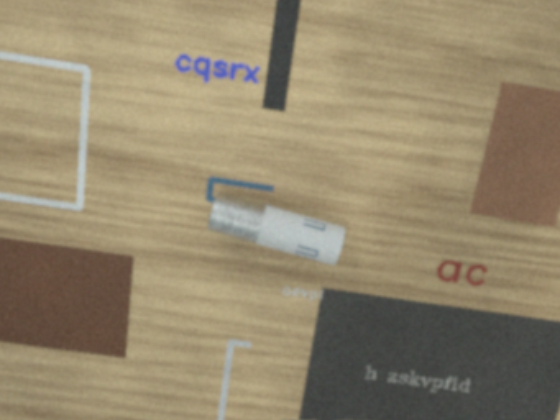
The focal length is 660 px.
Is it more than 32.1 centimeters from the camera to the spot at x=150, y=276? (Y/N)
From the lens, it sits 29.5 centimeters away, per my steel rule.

N.

